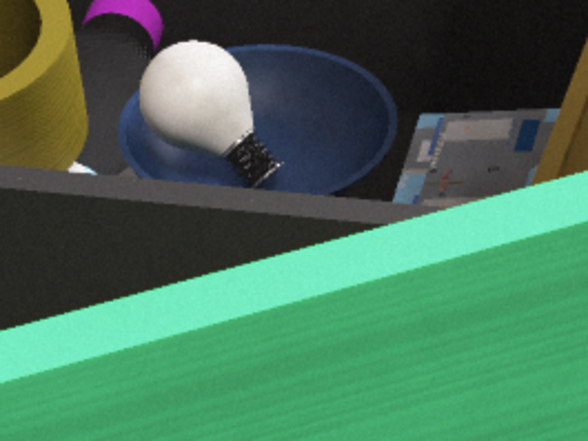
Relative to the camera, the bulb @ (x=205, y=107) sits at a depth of 258 cm.
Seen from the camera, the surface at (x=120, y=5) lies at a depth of 281 cm.
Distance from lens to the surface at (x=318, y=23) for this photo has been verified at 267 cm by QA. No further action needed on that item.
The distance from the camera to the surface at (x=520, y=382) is 176 cm.
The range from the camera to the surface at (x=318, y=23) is 267 cm.
